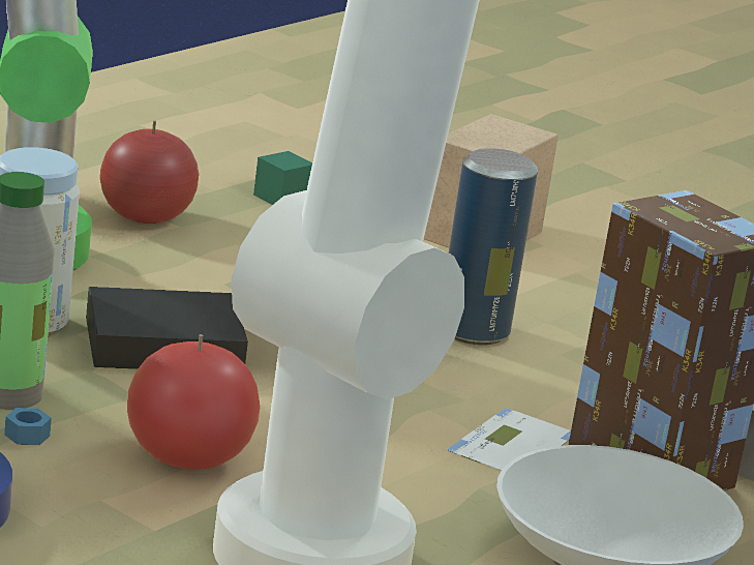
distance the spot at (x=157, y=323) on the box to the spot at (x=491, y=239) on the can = 0.25 metres
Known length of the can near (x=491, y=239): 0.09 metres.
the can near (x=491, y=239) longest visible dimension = 0.09 metres
